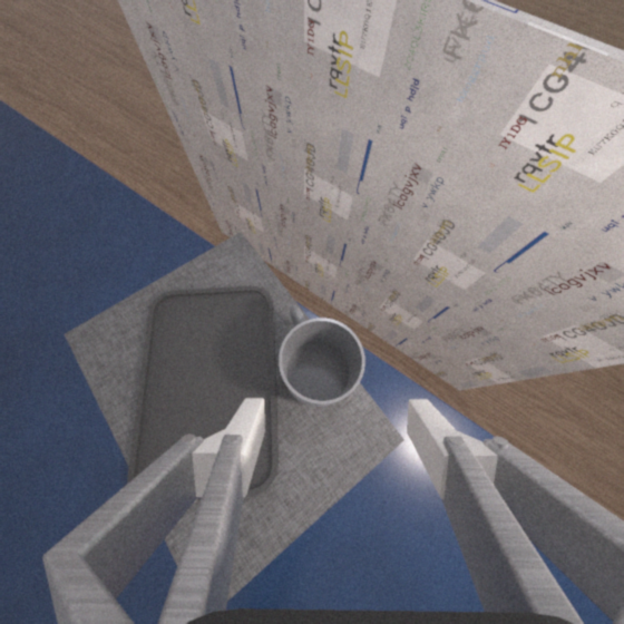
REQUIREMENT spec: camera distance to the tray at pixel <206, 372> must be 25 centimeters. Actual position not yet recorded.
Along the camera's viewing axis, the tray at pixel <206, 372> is 38.8 centimeters out.
